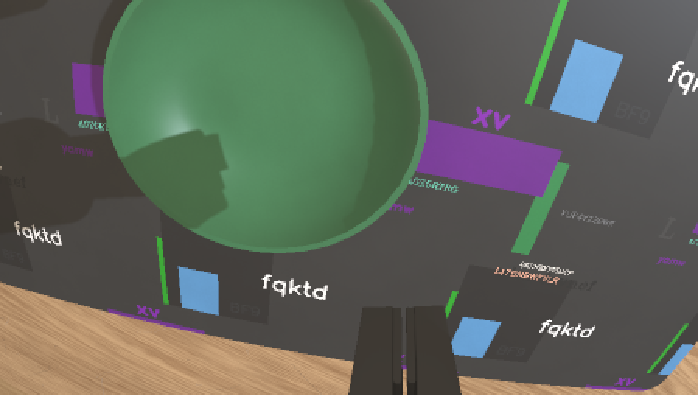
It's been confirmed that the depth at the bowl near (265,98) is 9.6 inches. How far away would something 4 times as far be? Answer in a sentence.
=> Going by the figure you gave, it's 38.4 inches.
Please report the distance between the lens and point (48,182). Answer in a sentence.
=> The distance from the camera to point (48,182) is 11.3 inches.
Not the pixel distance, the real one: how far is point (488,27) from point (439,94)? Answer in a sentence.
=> The vector from point (488,27) to point (439,94) has a length of 1.6 inches.
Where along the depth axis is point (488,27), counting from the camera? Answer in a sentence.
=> The camera is separated from point (488,27) by 8.6 inches.
